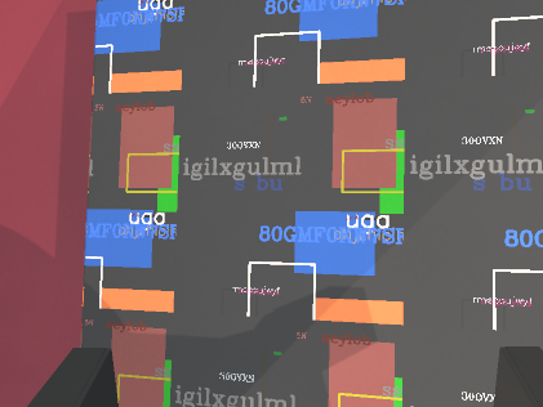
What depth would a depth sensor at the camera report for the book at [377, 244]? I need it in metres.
roughly 0.137 meters
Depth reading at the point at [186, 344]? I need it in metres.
roughly 0.149 meters
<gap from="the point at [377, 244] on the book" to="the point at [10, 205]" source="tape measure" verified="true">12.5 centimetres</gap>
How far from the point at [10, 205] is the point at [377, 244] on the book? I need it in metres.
0.125 meters
